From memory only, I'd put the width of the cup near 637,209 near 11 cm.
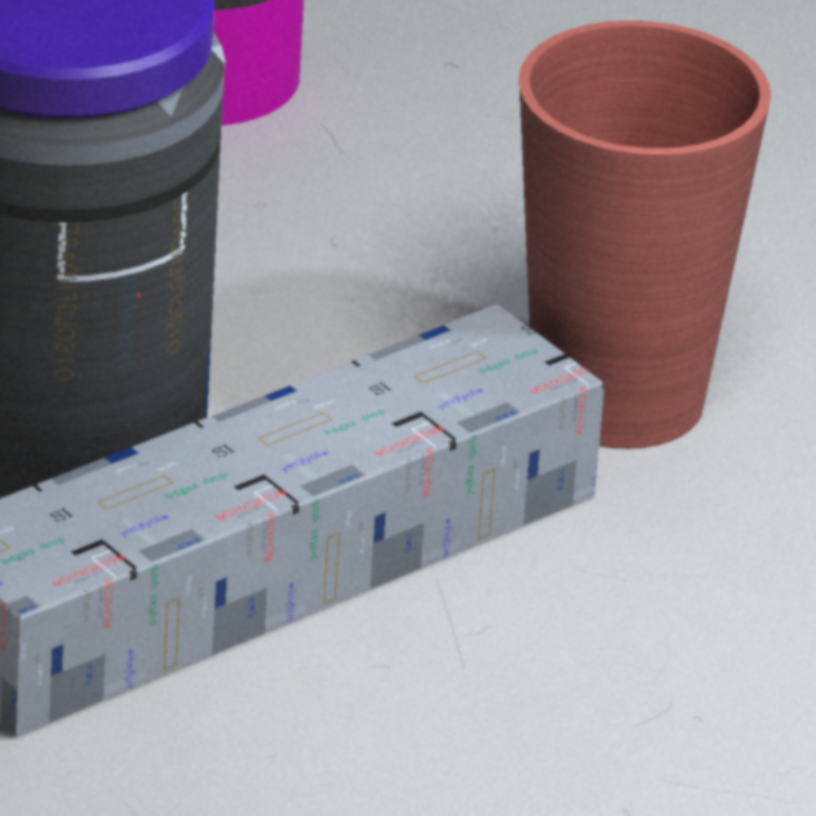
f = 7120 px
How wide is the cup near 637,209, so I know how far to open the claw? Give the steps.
Distance from the camera ≈ 193.4 cm
Opposite edges: (526, 239), (741, 230)
Span in the image = √((741 - 526)² + (239 - 230)²) = 215 px
Physical span = distance from the camera × span in the image / focal length = 193.4 × 215 / 7120 = 5.8 cm
